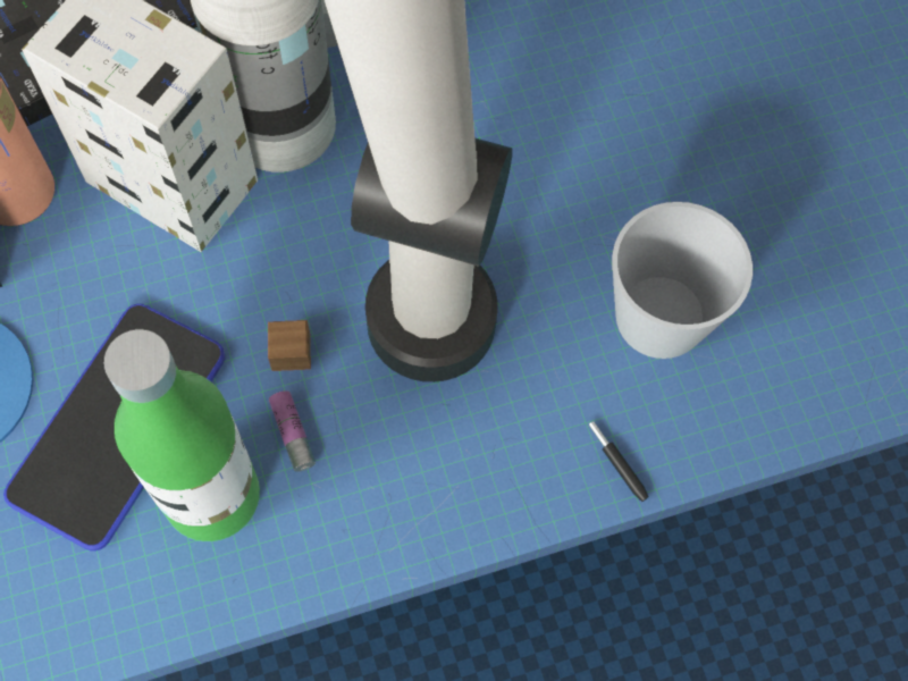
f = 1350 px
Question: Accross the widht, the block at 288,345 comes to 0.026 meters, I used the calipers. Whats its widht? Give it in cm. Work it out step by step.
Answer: Real size ~ 2.6 cm (given)
No estimate is needed, so the answer is 2.6 cm.
